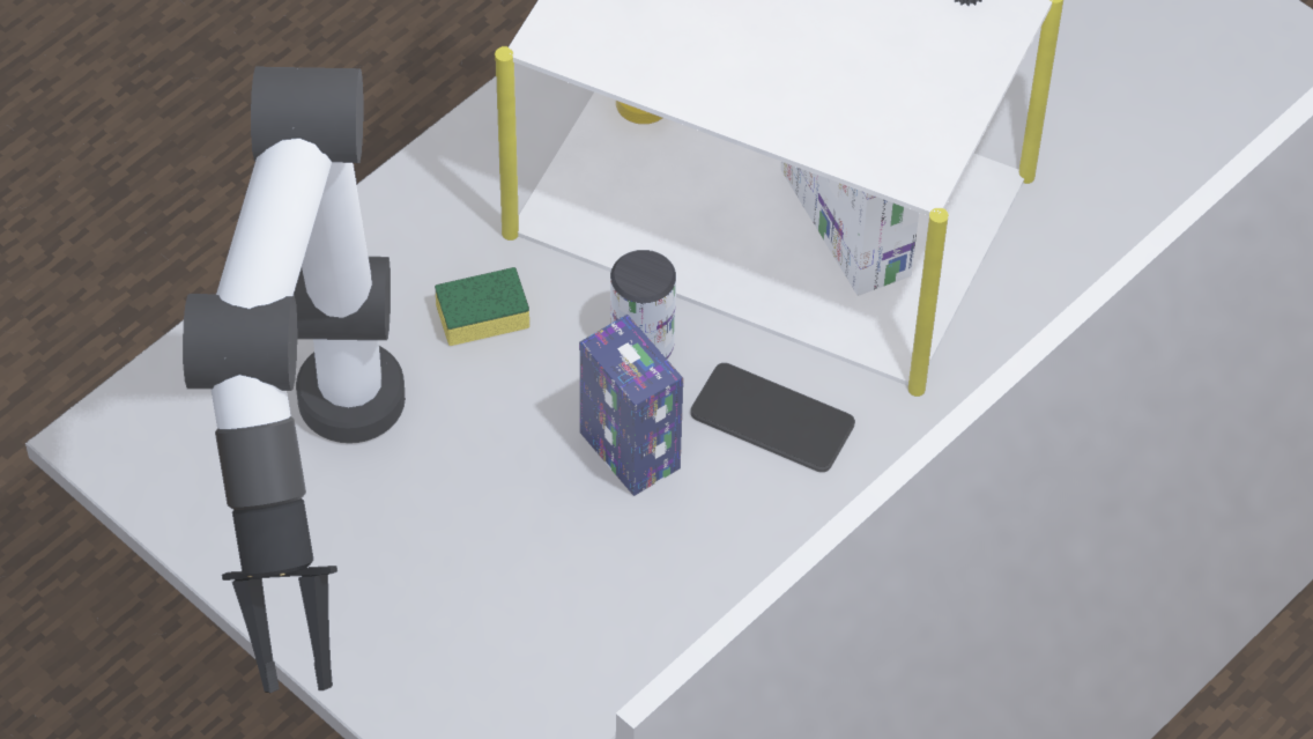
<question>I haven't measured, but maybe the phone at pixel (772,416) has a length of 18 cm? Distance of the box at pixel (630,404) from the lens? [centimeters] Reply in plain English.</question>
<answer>349 cm.</answer>
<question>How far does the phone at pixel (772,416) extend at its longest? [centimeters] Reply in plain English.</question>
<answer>Somewhere around 15 cm.</answer>
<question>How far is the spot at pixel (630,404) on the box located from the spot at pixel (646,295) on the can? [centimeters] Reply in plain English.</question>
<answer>Approximately 16 cm.</answer>
